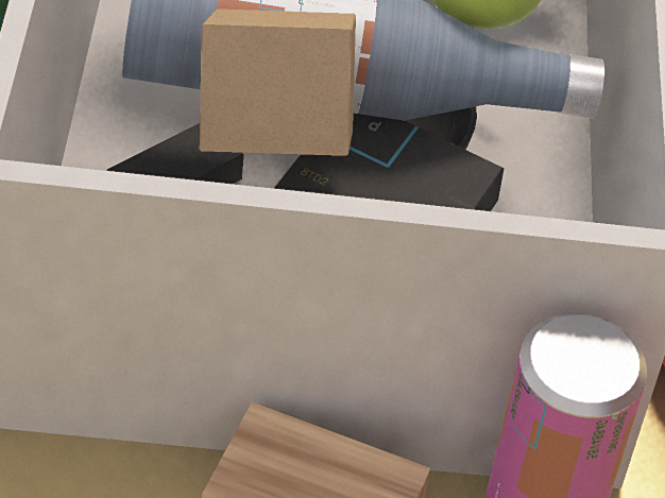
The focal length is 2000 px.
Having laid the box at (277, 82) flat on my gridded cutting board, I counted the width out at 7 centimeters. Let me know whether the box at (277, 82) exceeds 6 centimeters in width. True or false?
true

